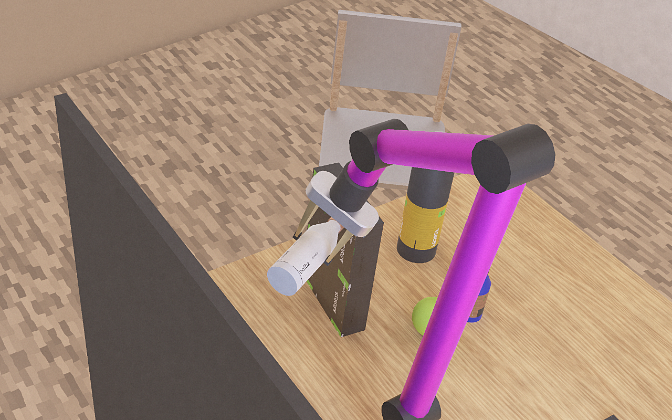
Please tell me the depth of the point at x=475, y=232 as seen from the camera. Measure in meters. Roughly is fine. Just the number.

1.09

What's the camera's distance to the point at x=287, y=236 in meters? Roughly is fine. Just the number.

3.37

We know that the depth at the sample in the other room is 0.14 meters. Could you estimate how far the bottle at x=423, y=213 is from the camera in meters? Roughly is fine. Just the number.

1.84

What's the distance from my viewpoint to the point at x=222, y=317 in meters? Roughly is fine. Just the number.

1.08

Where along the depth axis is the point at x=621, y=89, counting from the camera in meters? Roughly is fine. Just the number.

4.45

